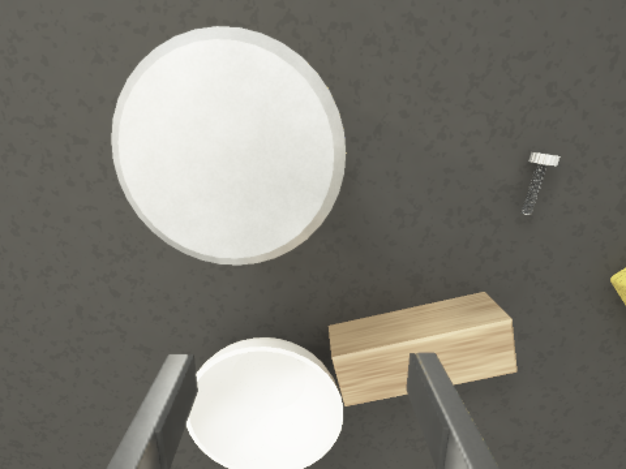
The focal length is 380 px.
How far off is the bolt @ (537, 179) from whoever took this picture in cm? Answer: About 22.1 cm.
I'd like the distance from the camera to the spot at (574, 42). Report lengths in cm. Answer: About 20.8 cm.
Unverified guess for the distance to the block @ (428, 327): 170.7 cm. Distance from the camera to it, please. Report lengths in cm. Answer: About 22.9 cm.
